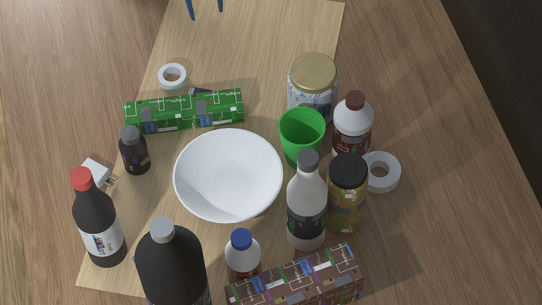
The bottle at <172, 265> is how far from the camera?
about 47.2 inches
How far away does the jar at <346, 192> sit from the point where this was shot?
about 55 inches
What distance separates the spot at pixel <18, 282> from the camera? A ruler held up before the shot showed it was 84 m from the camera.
I think there's been a mix-up: it looks like 84 inches, not 84 m.
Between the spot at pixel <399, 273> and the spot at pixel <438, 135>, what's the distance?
about 10.4 inches
